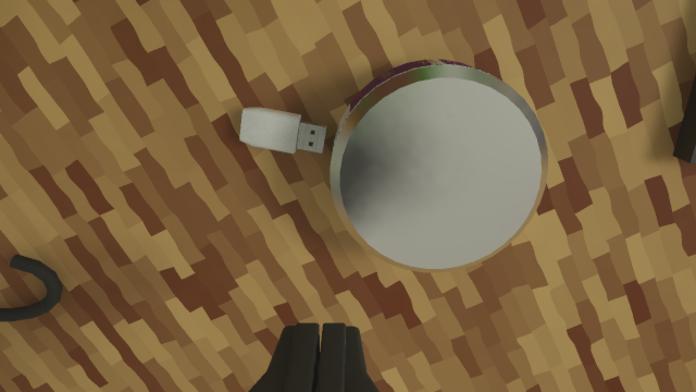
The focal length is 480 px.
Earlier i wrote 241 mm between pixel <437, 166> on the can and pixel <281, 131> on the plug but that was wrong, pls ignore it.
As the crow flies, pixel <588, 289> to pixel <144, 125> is 227 mm.
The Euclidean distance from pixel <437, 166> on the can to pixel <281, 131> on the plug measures 69 mm.
